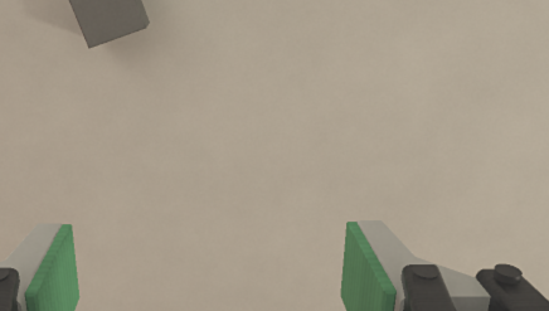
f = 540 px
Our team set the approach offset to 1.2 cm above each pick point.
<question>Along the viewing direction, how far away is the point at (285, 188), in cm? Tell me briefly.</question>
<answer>Estimated at 27.2 cm.</answer>
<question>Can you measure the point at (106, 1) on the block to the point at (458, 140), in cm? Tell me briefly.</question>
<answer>About 17.8 cm, straight-line.</answer>
